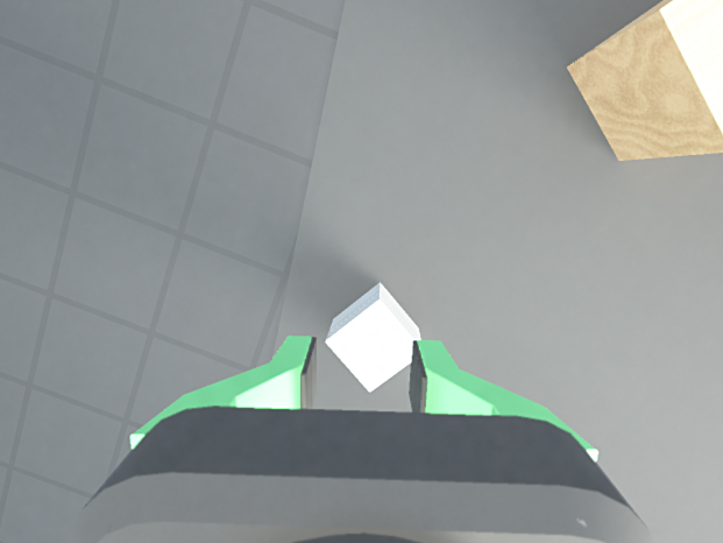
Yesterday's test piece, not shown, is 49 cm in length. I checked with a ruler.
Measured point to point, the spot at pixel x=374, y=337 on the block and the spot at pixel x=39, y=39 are 19.8 cm apart.
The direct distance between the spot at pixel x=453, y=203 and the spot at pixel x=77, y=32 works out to 18.3 cm.
